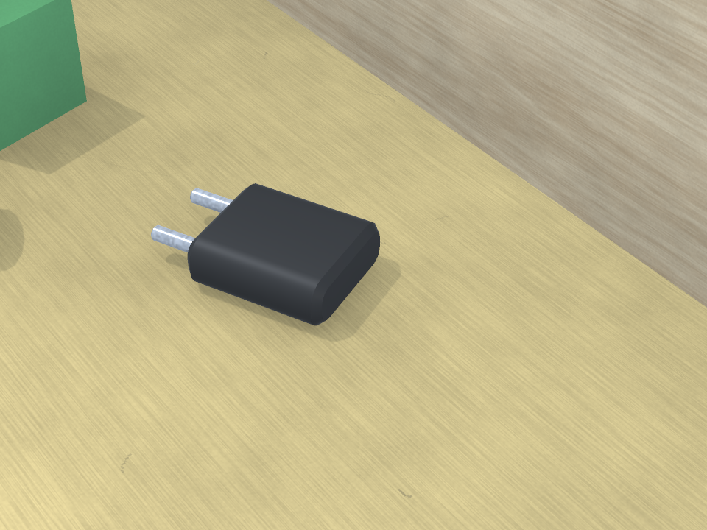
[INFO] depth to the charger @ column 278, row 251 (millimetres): 356
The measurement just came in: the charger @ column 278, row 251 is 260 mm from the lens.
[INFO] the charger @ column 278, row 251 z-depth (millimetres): 260
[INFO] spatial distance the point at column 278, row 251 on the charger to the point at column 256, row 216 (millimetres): 12
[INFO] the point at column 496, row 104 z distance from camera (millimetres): 325
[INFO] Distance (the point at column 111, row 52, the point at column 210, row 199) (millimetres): 75
